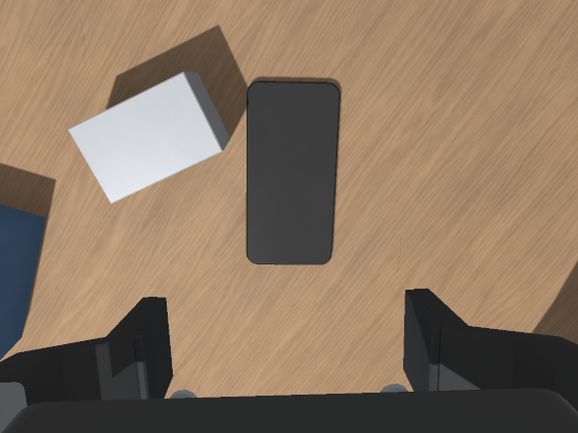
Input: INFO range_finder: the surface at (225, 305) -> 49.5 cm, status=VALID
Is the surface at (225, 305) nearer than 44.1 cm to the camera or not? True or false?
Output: False.
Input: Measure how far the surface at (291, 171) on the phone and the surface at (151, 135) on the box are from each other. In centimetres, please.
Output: ~13.7 cm.
